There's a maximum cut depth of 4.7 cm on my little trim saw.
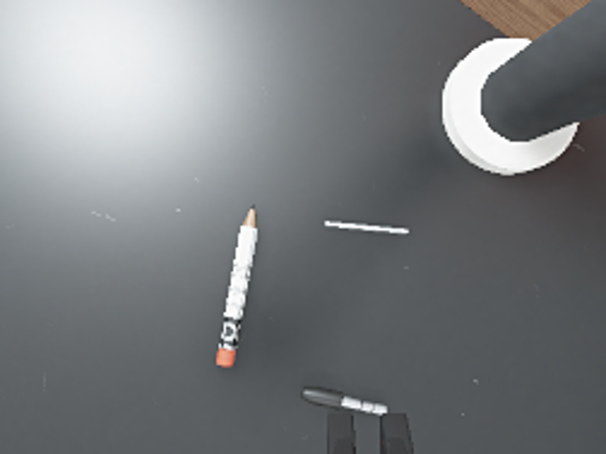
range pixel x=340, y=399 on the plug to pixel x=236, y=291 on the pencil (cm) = 9.3
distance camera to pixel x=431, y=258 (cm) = 39.4
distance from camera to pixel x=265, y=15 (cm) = 39.3
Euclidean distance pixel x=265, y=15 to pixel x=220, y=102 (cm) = 6.7
